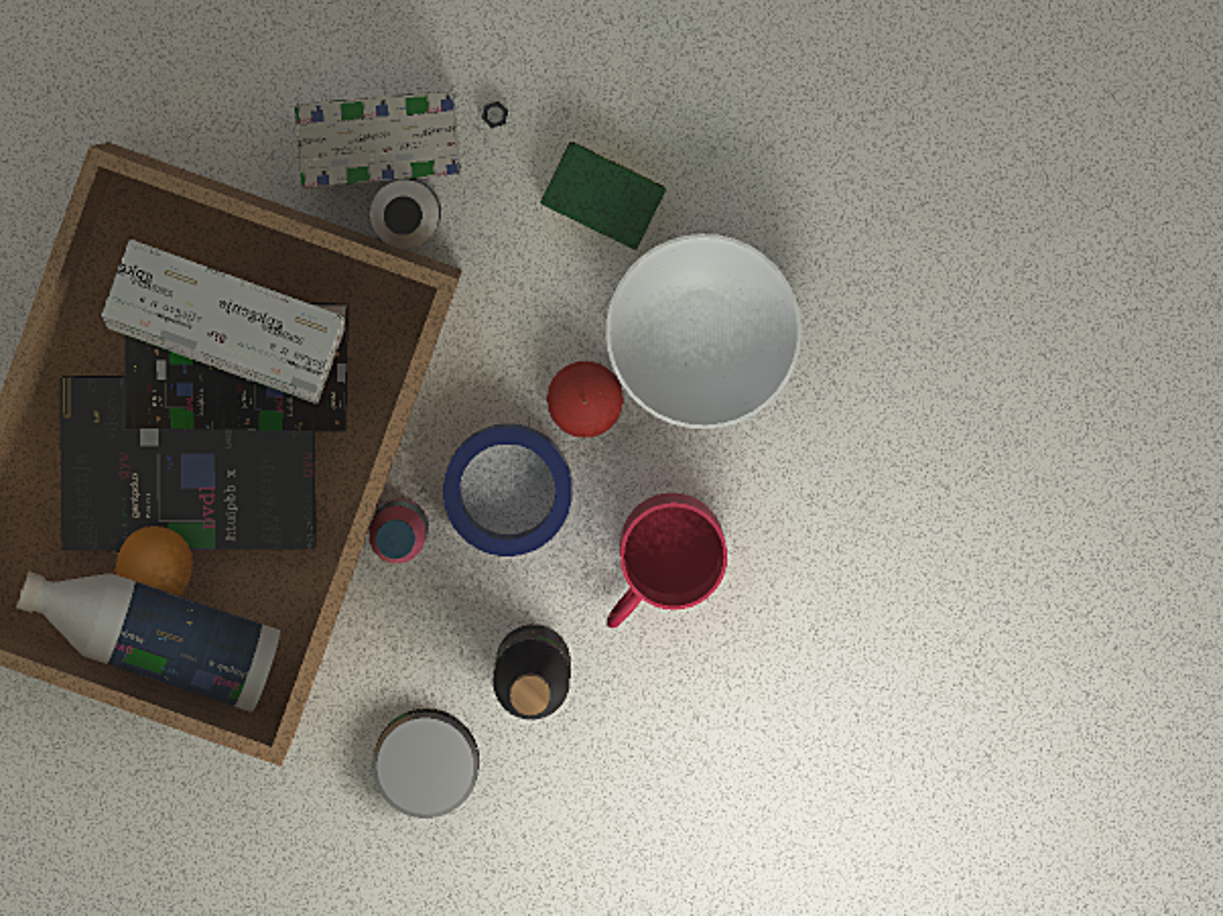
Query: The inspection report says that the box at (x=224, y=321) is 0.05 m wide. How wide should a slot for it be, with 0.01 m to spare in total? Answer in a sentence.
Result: It works out to 0.06 m.
